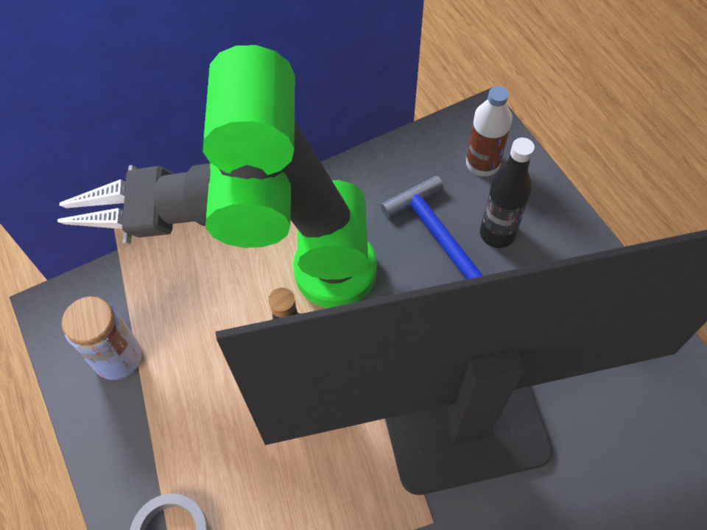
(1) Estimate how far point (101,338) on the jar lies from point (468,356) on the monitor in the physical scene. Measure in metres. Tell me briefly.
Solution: My estimate is 0.501 meters.
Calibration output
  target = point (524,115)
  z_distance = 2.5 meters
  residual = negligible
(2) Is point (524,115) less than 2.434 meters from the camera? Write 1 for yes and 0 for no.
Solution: 0
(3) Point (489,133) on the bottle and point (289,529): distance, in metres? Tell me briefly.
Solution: 0.732 meters
